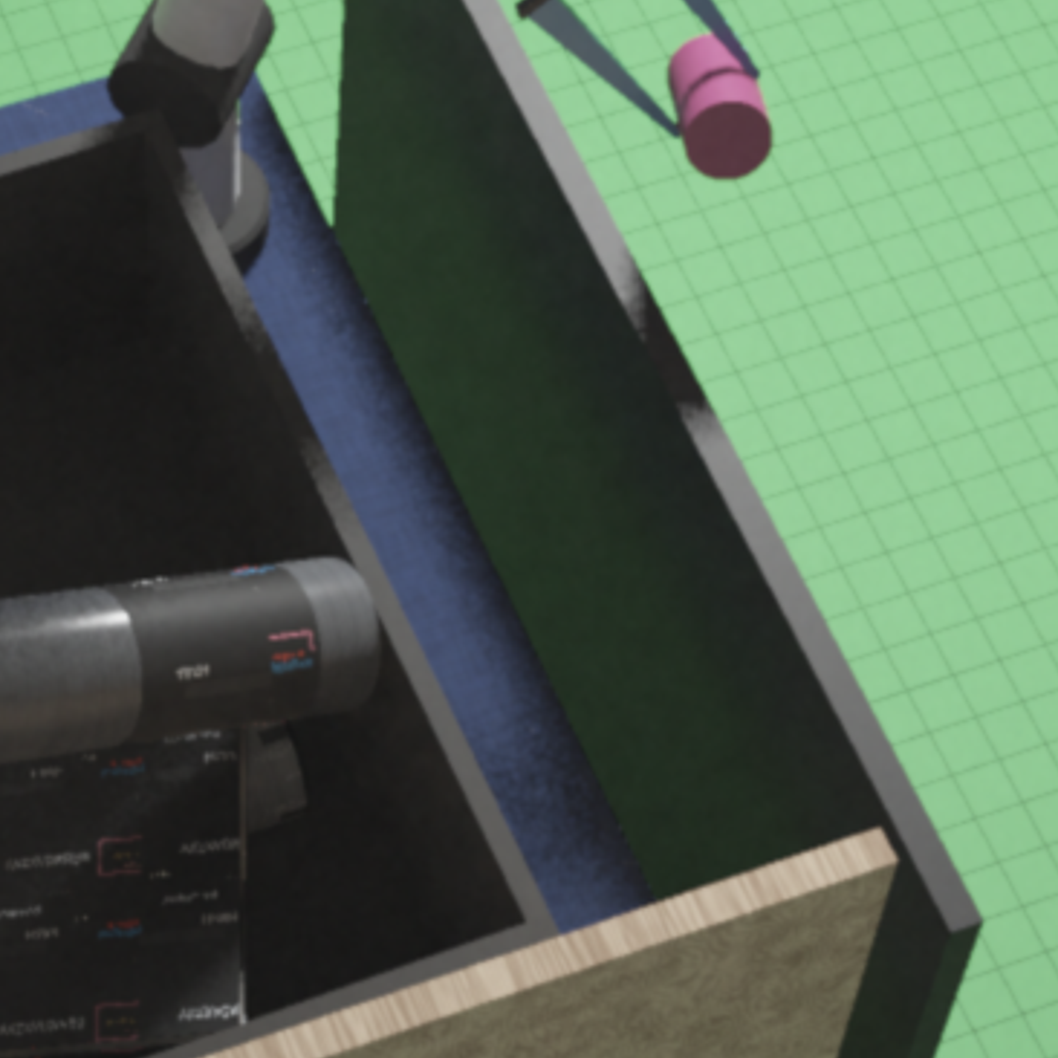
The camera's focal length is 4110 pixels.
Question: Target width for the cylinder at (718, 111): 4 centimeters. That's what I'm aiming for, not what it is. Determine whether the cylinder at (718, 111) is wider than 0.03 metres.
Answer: yep

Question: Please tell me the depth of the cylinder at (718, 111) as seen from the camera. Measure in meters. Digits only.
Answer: 2.35

